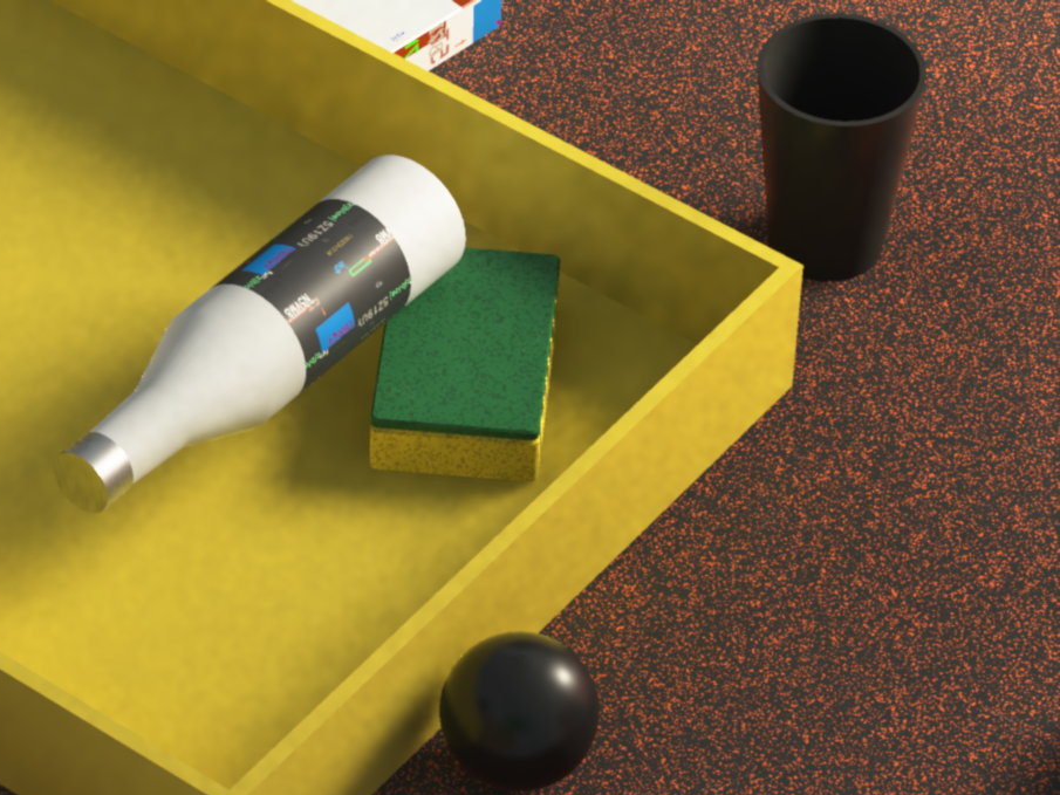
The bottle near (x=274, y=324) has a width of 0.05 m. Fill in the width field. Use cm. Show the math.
Real size ~ 5.0 cm (as stated)
There's nothing to calculate: the width is 5.0 cm.
